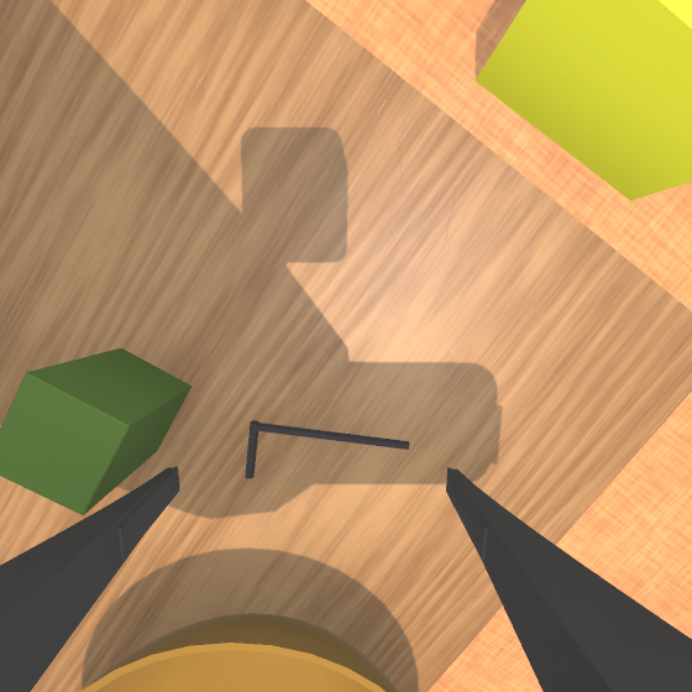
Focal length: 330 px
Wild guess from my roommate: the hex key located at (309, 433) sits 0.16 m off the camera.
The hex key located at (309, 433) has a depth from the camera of 0.142 m.
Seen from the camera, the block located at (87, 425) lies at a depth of 0.098 m.
